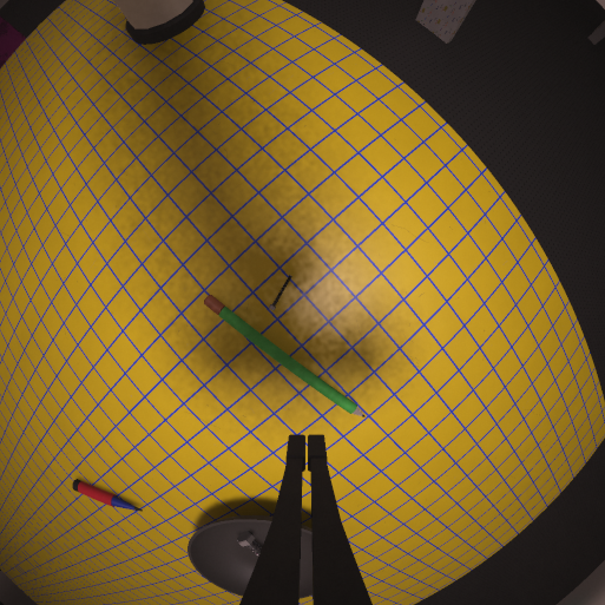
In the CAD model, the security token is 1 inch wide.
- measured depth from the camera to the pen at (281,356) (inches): 8
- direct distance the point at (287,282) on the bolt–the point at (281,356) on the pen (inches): 2
